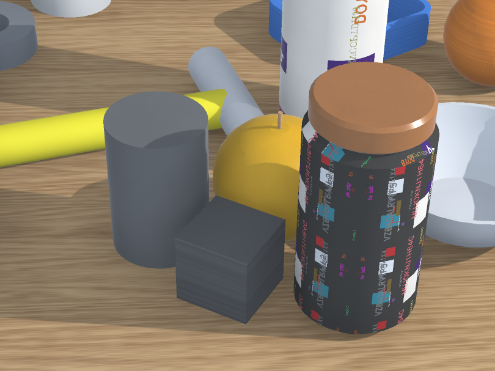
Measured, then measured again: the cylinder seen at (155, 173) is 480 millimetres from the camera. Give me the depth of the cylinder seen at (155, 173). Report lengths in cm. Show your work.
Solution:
Distance = 48.0 cm, as given
No estimate is needed, so the answer is 48.0 cm.
